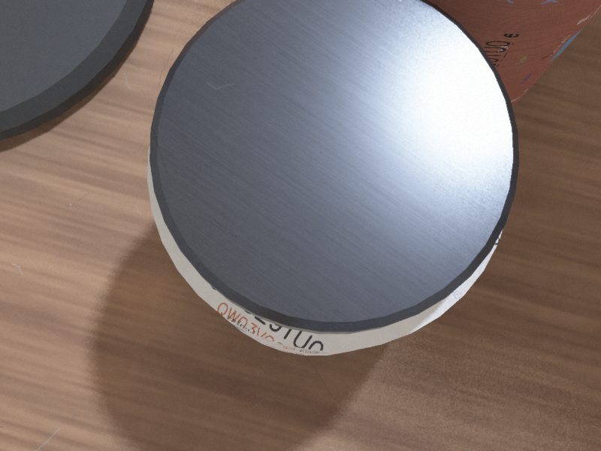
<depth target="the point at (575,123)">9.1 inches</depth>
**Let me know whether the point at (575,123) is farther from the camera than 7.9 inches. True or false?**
true

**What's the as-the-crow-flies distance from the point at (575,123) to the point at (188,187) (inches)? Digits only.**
5.7

